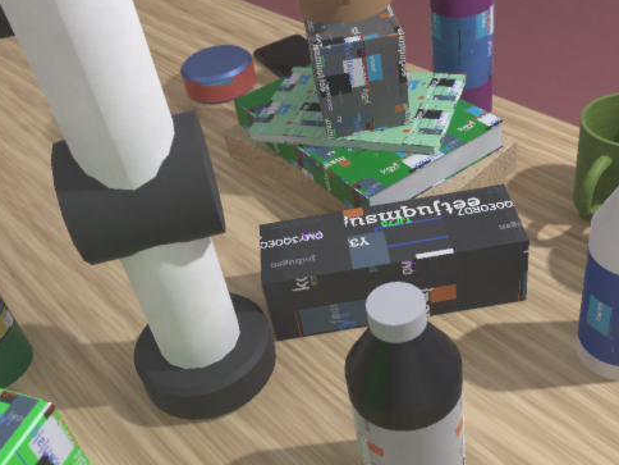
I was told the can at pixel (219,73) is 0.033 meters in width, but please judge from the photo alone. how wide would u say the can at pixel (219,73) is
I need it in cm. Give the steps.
Distance from the camera ≈ 86.2 cm
Opposite edges: (184, 83), (254, 65)
Span in the image = √((254 - 184)² + (83 - 65)²) = 72 px
Focal length ≈ 750 px
Real span = distance from the camera × span in the image / focal length = 86.2 × 72 / 750 = 8.3 cm
